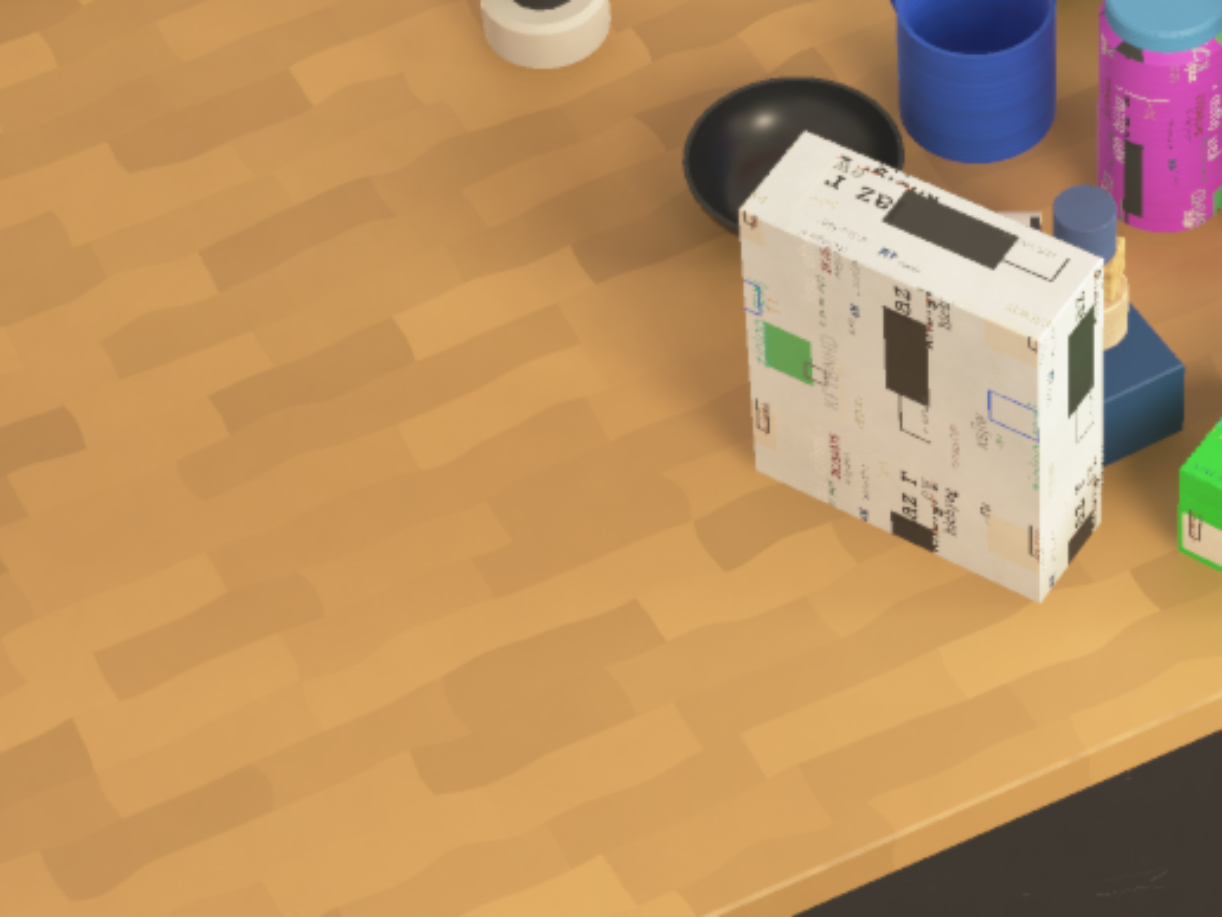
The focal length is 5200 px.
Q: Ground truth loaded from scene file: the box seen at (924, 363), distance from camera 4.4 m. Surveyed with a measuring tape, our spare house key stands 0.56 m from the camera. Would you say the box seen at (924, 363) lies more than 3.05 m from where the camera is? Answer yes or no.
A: yes
